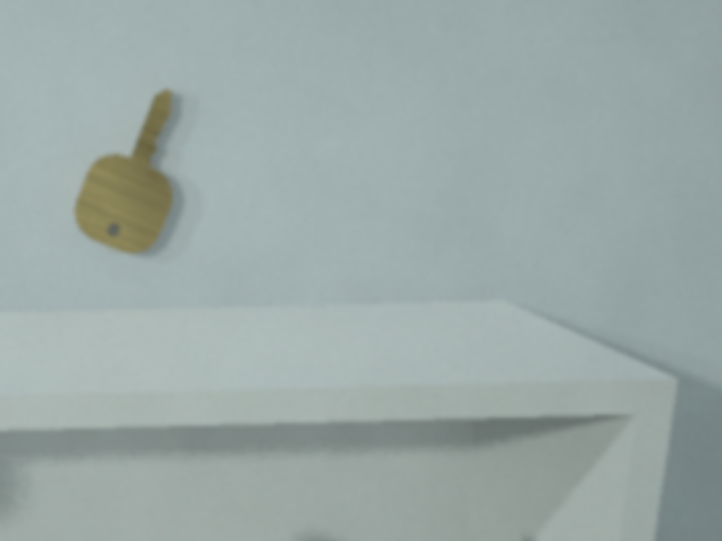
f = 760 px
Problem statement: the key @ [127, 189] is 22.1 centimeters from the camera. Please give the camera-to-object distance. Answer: 22.1 centimeters.
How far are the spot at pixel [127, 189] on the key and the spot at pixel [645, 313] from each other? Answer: 17 centimeters.
